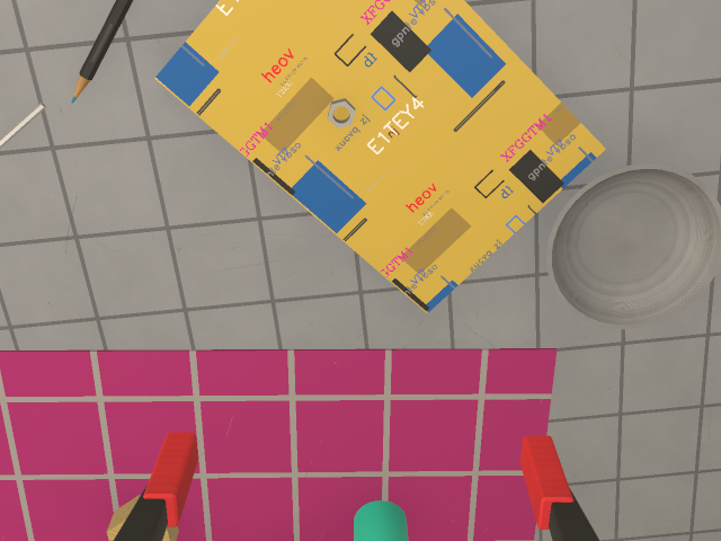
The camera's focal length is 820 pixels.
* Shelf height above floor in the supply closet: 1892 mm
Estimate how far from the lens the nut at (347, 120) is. ~426 mm
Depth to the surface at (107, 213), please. ~463 mm
